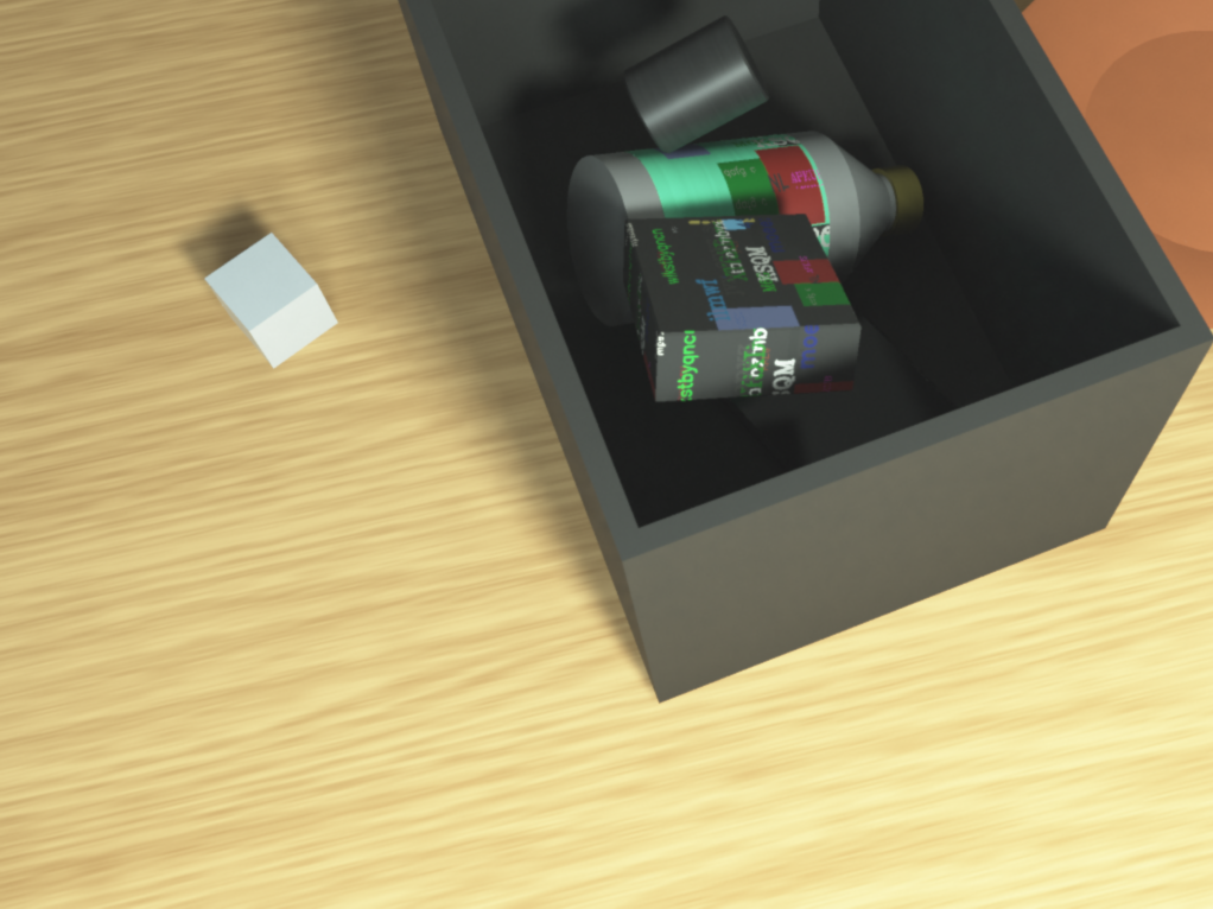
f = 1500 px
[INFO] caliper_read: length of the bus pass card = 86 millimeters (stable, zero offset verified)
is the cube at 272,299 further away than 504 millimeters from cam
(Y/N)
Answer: Y
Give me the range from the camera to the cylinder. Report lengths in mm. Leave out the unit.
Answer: 570
